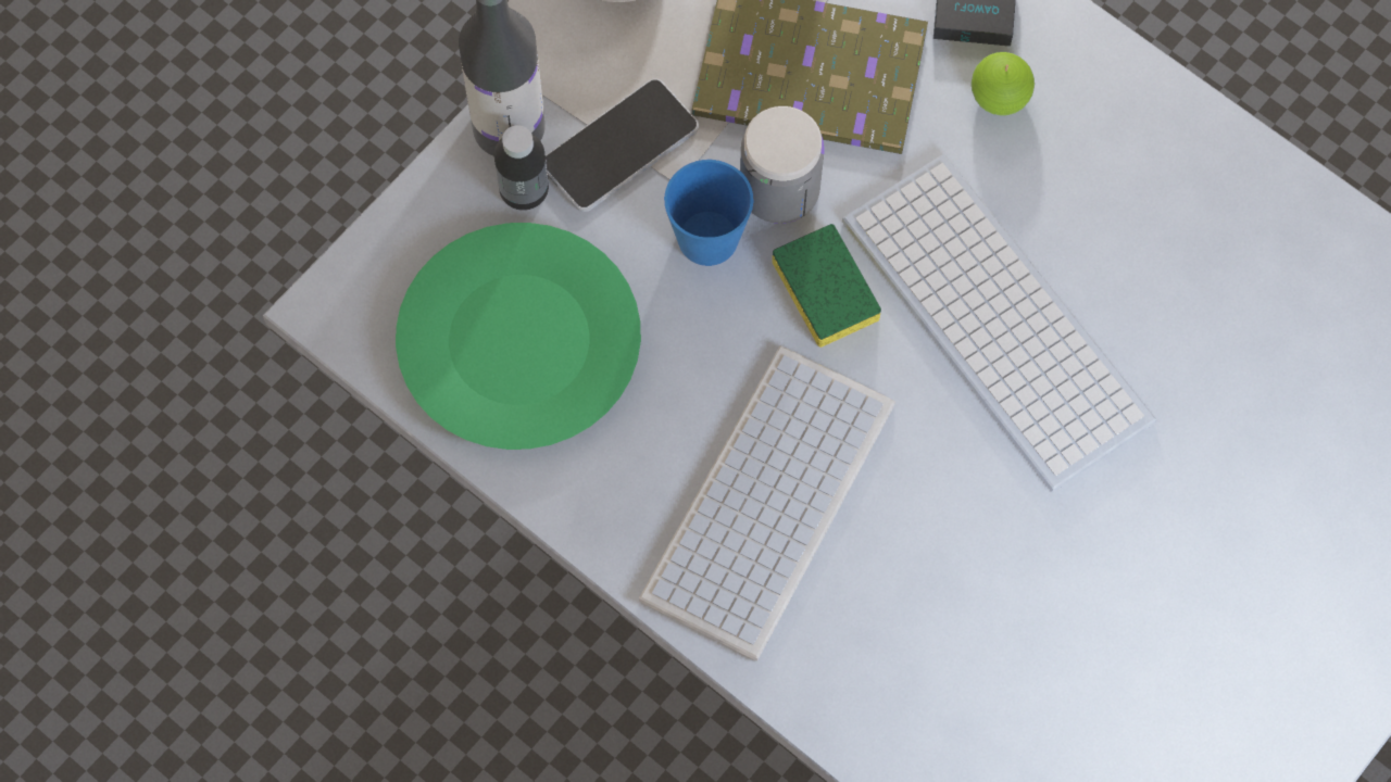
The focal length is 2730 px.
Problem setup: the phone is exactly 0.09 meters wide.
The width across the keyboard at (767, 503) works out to 0.15 meters.
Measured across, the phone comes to 0.09 meters.
